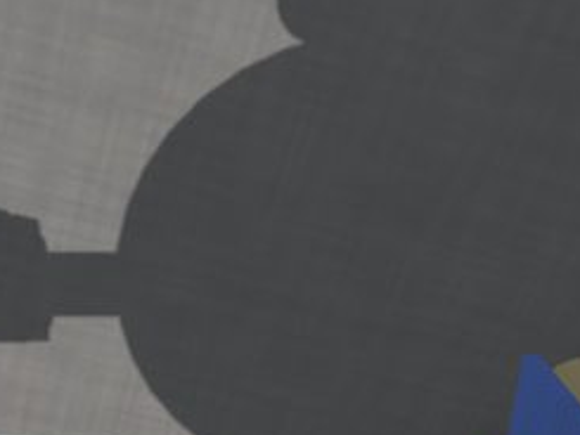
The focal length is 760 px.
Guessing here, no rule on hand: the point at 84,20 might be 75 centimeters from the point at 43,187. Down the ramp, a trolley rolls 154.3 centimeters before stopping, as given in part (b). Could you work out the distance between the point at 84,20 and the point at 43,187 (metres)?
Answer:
Around 0.033 m
